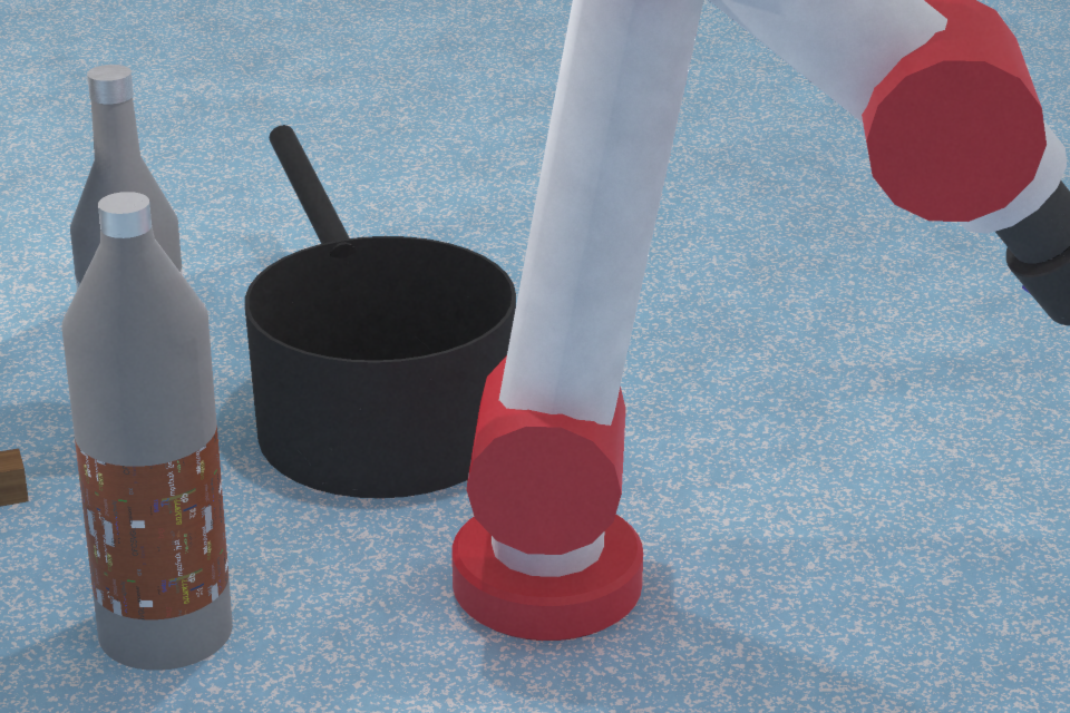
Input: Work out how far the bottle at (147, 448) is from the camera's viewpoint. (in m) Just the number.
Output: 1.3
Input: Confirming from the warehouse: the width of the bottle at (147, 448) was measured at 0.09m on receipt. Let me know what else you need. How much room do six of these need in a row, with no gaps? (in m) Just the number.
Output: 0.54
